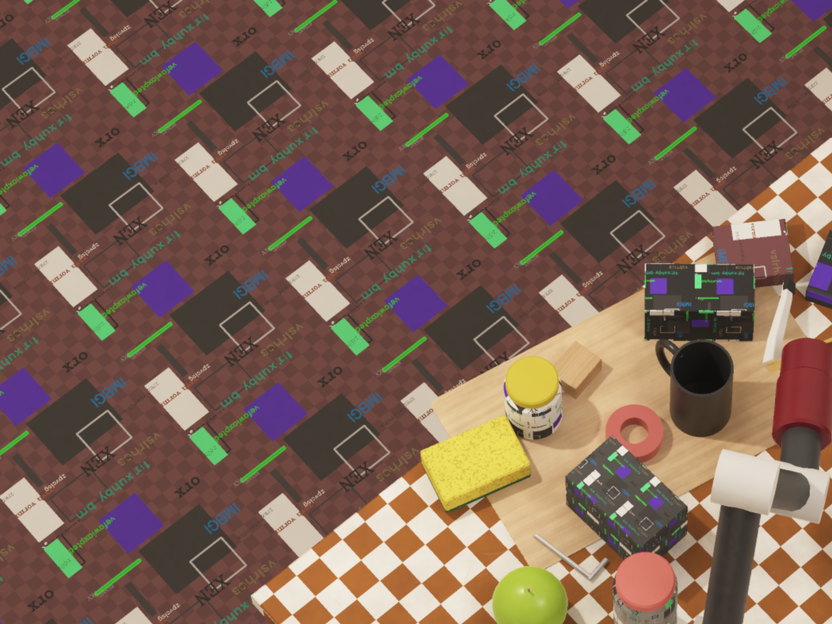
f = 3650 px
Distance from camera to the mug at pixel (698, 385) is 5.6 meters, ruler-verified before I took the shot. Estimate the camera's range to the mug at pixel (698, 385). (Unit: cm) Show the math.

Distance = 560.0 cm (given)
Answer: 560.0 cm
